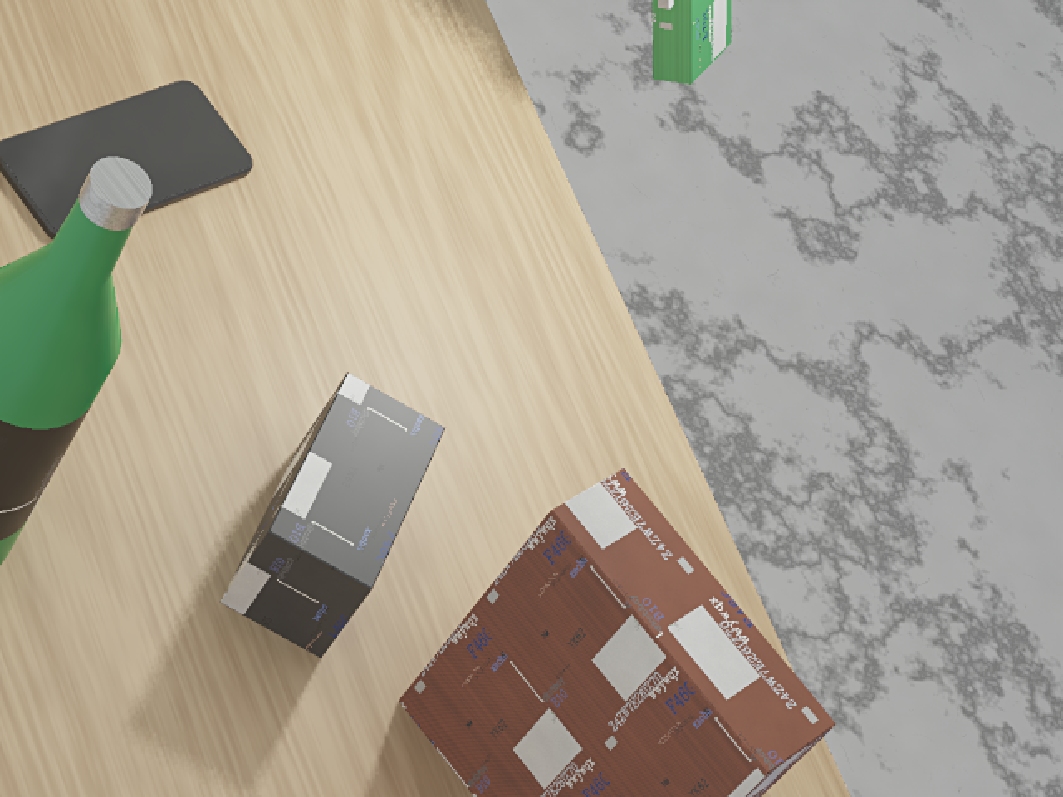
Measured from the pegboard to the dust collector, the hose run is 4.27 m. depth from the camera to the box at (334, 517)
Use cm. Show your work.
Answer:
Physical size ≈ 14.6 cm
Edges: (277, 632), (394, 399)
Size in the image = √((394 − 277)² + (632 − 399)²) = 261 px
Focal length ≈ 2960 px
Depth = focal length × physical size ÷ size in the image = 2960 × 14.6 ÷ 261 = 165.6 cm
